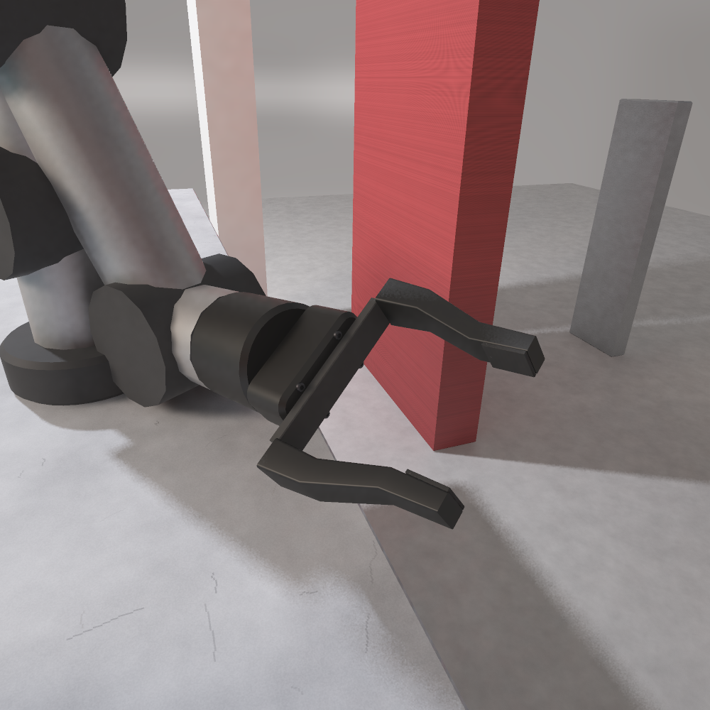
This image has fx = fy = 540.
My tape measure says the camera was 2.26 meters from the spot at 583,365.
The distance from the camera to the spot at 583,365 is 2.26 meters.
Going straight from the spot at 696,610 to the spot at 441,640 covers 0.59 meters.
